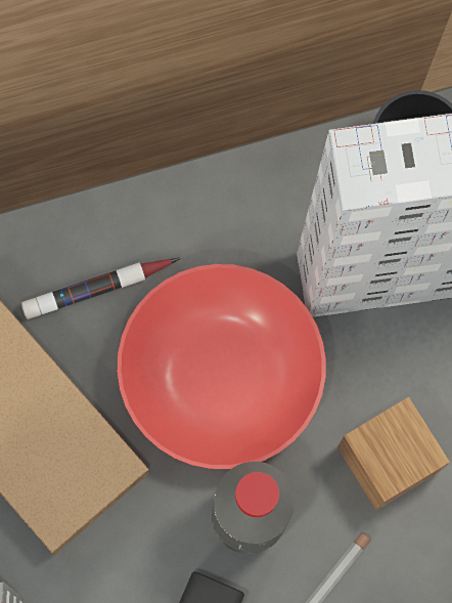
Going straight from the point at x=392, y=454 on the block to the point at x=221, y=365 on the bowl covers 16 cm.
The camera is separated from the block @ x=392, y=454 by 132 cm.
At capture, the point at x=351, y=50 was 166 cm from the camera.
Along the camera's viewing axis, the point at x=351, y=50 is 166 cm out.
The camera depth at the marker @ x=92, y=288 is 142 cm.
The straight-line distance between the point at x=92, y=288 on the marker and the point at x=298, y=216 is 18 cm.
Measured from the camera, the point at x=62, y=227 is 144 cm away.
